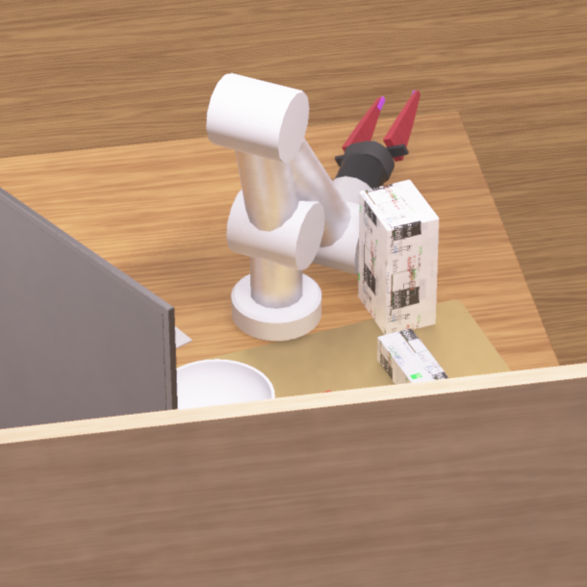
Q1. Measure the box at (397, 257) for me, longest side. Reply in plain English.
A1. I'd say 0.18 meters.

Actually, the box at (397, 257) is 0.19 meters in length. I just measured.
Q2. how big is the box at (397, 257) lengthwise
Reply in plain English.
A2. Based on your figure, 0.19 meters.

